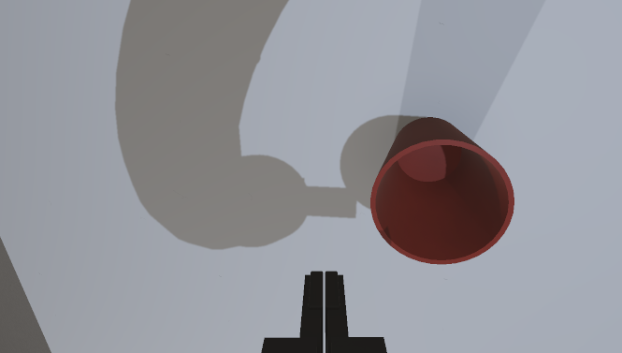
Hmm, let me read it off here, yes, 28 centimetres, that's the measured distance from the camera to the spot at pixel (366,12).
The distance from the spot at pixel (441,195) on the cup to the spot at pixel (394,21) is 13.4 centimetres.
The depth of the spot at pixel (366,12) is 28 centimetres.
